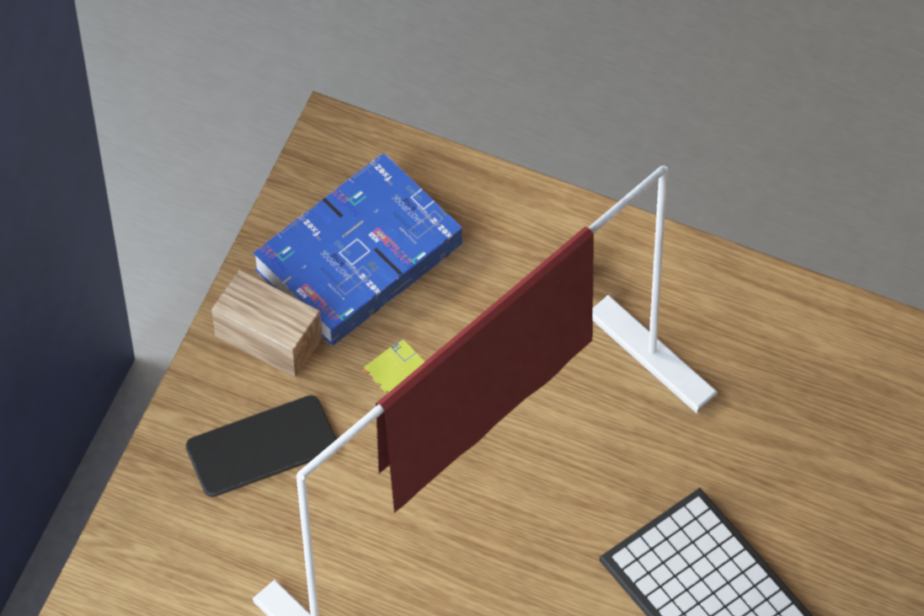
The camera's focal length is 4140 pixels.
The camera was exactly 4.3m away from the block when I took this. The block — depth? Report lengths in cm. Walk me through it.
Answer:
Distance = 430.0 cm (as stated)
No estimate is needed, so the answer is 430.0 cm.
